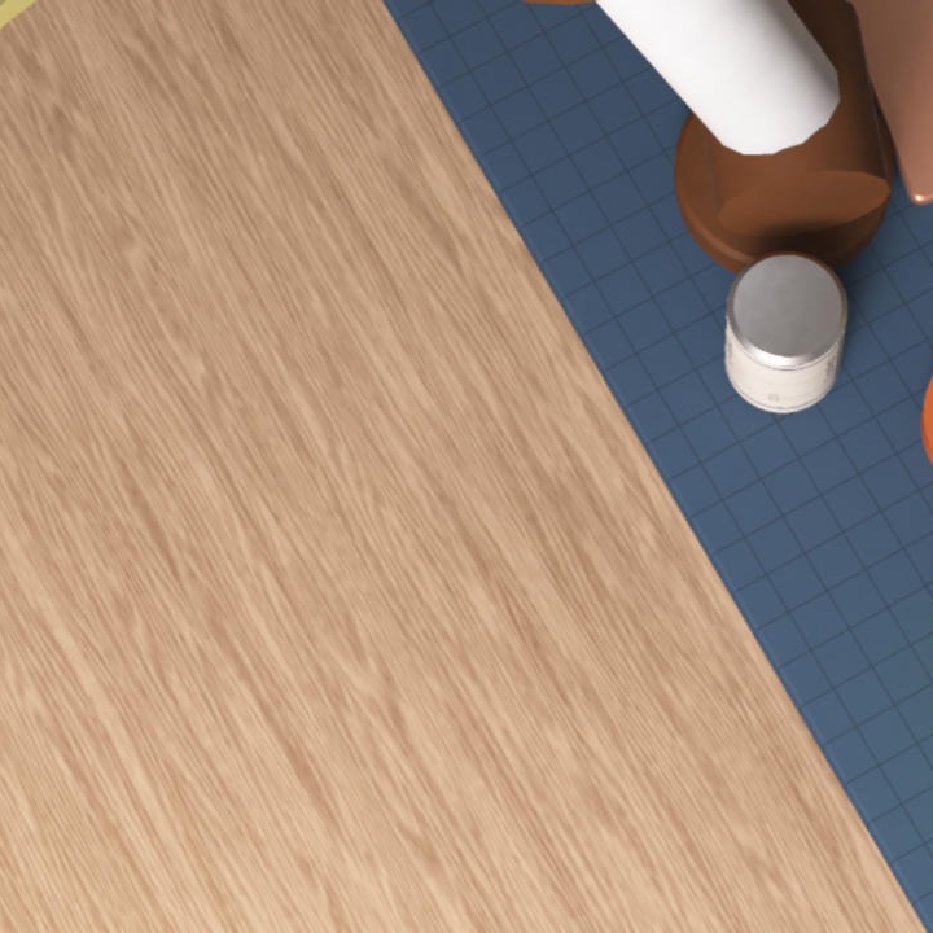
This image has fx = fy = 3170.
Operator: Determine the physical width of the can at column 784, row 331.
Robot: 7cm
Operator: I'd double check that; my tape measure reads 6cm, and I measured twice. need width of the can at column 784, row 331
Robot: 6cm
